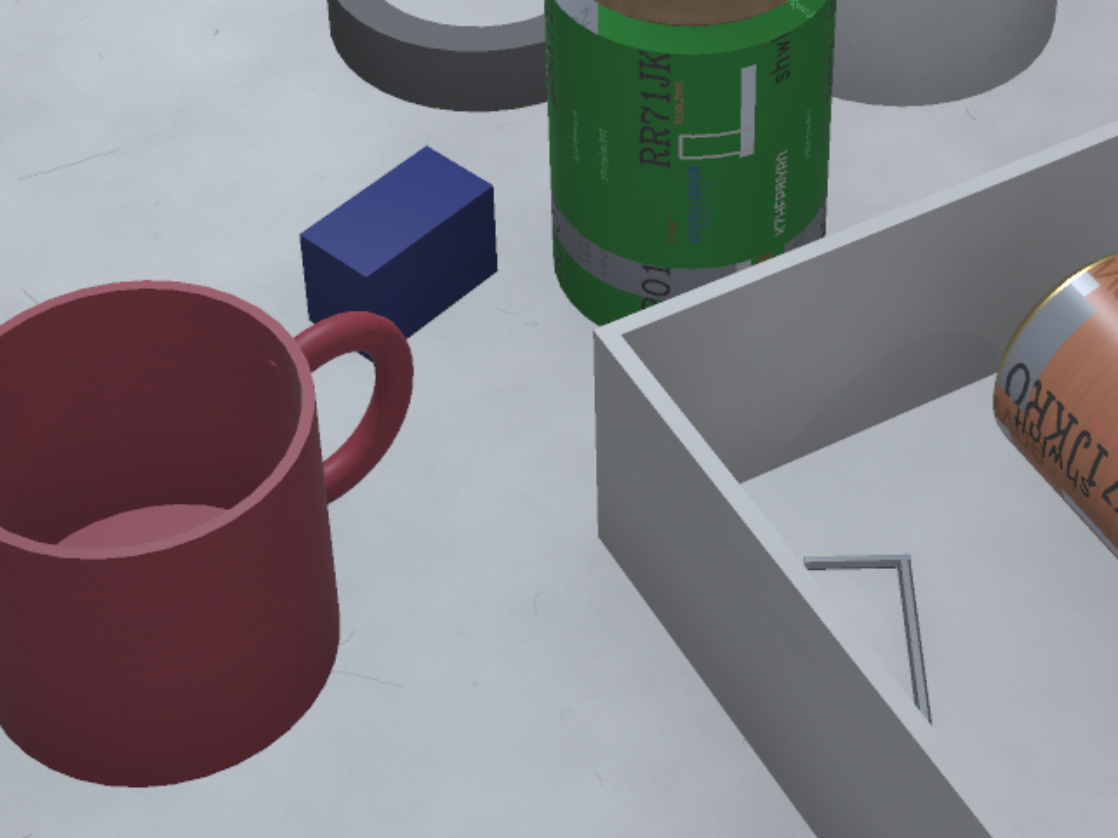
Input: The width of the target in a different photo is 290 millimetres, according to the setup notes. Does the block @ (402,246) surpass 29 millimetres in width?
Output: Yes
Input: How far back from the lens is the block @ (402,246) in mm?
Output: About 766 millimetres
